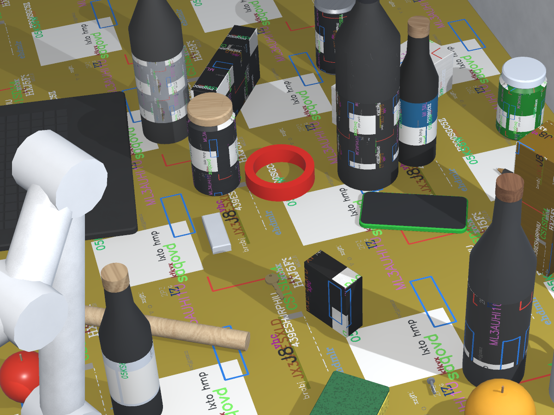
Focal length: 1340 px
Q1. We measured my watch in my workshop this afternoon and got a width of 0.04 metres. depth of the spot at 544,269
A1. approximately 1.75 metres

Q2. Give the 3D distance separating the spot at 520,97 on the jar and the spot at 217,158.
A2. approximately 0.44 metres

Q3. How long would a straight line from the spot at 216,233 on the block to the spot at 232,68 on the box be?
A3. approximately 0.29 metres

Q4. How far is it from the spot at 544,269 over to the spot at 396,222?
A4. approximately 0.21 metres

